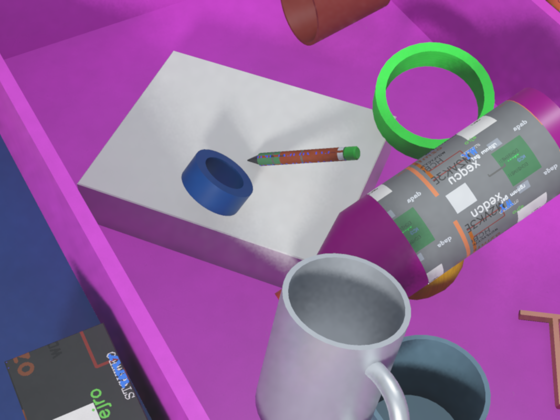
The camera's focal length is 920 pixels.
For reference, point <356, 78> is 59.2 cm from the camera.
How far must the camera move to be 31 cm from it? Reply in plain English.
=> That would be 28.2 cm.
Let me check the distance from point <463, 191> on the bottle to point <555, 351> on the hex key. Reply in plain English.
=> Straight-line distance, point <463, 191> on the bottle to point <555, 351> on the hex key: 11.6 cm.
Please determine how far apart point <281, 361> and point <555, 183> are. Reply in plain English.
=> Straight-line distance, point <281, 361> to point <555, 183>: 15.4 cm.
